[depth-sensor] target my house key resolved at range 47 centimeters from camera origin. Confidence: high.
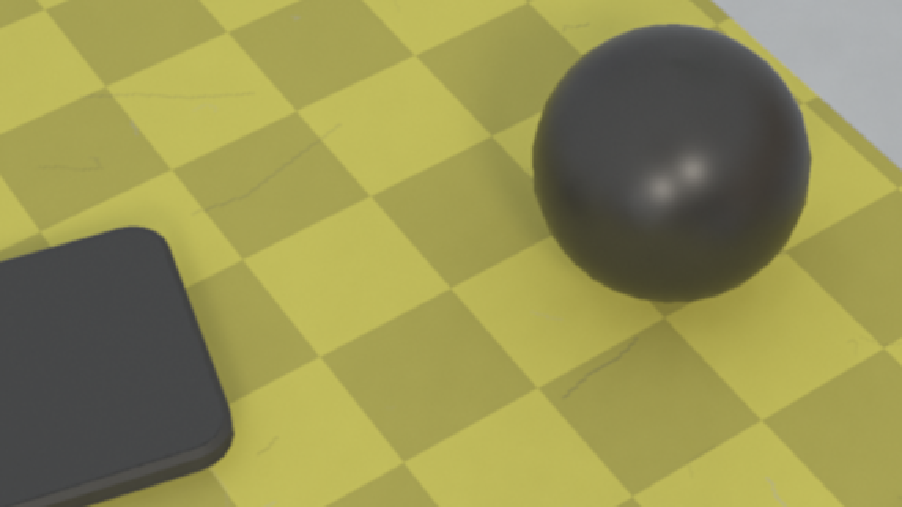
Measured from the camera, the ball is 50 centimeters away.
